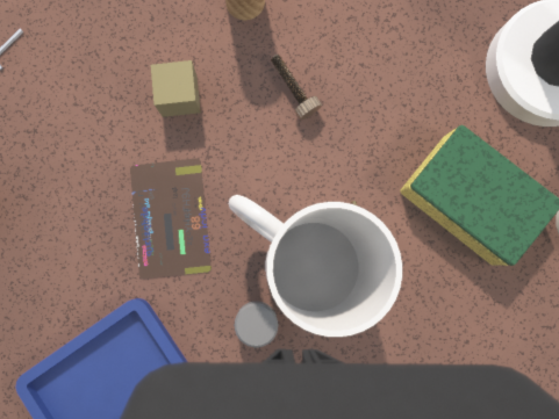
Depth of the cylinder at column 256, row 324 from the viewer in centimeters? 34.1
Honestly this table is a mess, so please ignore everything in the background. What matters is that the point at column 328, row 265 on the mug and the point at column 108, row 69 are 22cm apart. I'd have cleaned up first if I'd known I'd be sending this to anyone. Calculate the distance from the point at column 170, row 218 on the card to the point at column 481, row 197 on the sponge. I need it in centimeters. 21.4
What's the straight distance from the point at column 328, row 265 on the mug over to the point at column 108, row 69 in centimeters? 22
